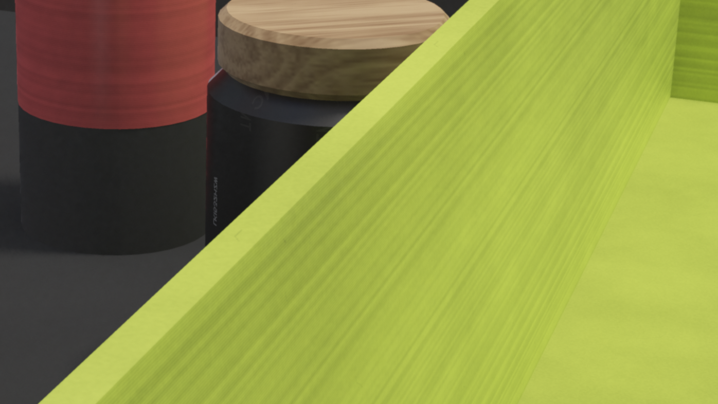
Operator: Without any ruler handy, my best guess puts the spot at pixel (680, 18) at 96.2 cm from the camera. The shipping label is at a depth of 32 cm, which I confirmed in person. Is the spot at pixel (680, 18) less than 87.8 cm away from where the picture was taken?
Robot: Yes
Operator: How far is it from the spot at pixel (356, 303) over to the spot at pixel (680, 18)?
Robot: About 44.5 cm
